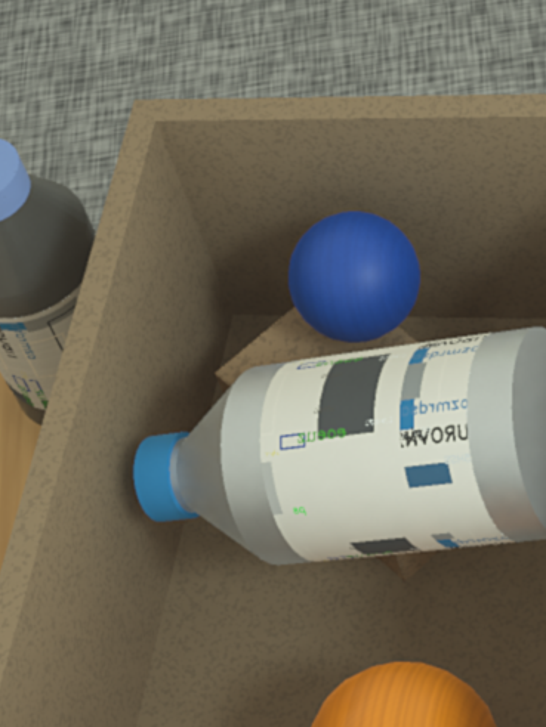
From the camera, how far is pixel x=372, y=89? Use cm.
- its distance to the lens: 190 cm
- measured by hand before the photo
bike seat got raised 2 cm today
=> 190 cm.
